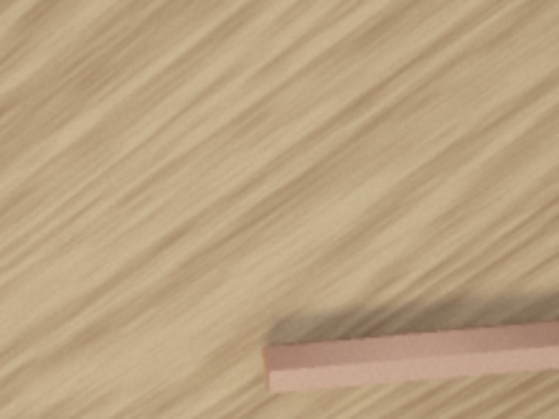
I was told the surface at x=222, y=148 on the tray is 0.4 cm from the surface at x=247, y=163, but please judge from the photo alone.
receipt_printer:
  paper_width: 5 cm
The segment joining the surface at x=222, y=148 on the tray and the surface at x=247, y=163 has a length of 0.5 cm.
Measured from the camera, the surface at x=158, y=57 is 13.8 cm away.
